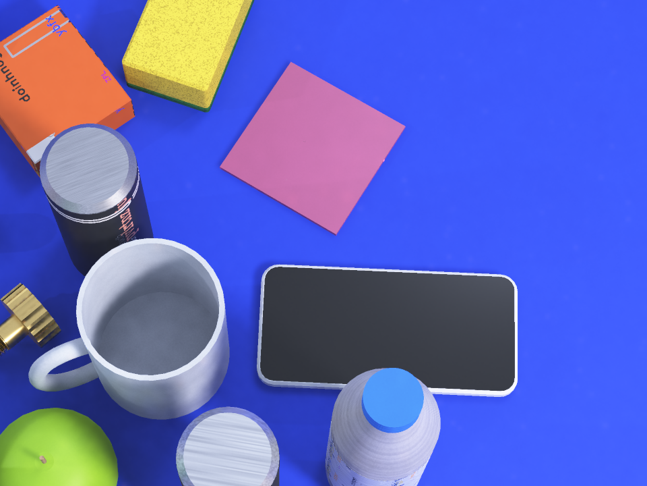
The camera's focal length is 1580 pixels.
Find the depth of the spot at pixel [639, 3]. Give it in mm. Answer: 1044 mm
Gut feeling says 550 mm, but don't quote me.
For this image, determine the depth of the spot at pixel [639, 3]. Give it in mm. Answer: 1044 mm
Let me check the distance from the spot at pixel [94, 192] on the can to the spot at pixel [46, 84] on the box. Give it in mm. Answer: 162 mm
